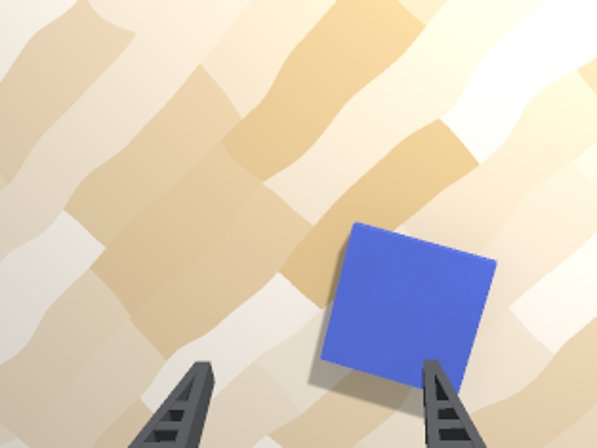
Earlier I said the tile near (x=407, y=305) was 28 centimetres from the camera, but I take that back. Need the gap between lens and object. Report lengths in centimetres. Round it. about 26 centimetres
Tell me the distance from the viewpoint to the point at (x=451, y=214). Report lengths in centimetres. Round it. about 26 centimetres
